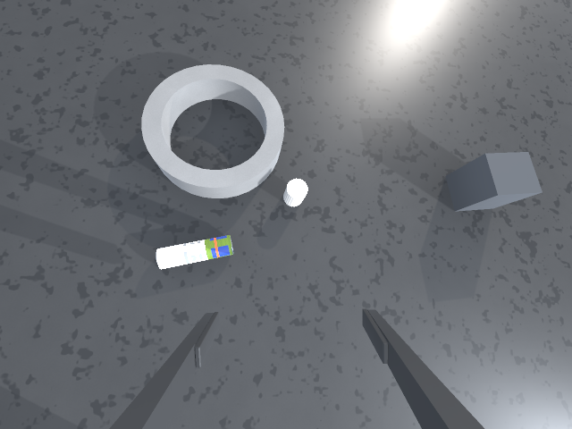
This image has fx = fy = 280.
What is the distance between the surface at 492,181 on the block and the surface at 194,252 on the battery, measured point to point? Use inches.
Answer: 8.6
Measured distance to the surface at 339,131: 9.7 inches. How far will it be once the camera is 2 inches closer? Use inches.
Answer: 7.7
